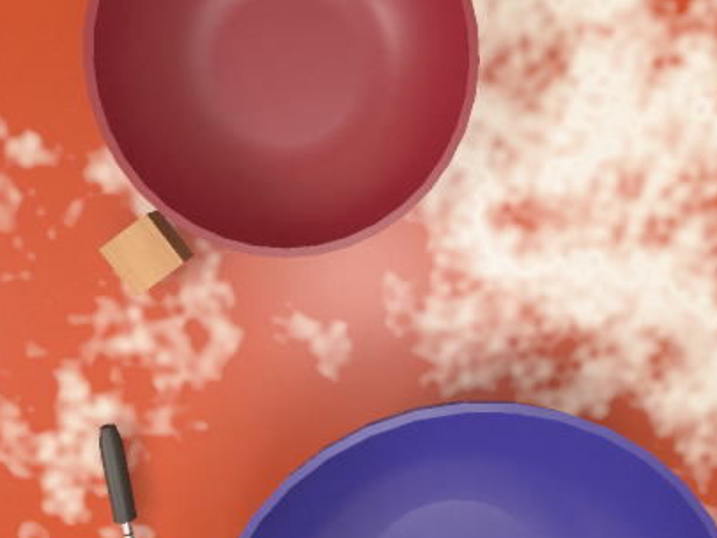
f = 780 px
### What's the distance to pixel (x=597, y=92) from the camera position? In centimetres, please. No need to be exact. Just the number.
27

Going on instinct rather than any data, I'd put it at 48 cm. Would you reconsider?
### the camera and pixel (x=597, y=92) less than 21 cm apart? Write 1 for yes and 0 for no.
0

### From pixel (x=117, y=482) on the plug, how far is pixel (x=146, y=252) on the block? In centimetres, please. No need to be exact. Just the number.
9

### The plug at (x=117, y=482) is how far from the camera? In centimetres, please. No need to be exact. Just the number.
28

